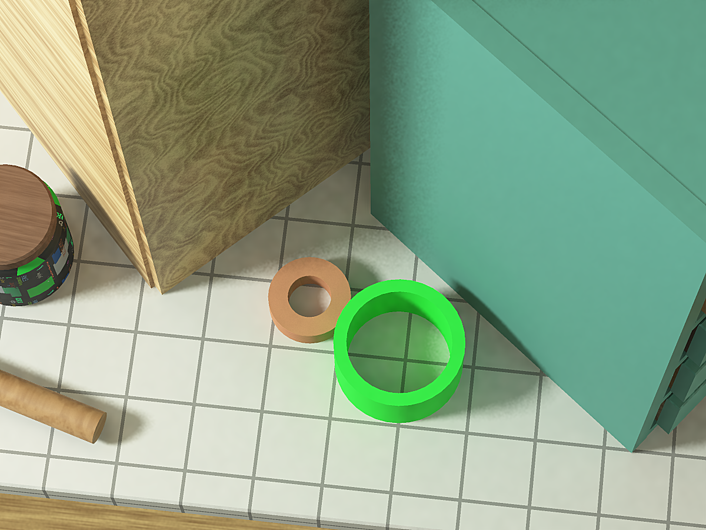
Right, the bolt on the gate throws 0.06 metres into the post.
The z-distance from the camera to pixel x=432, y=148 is 1.57 metres.
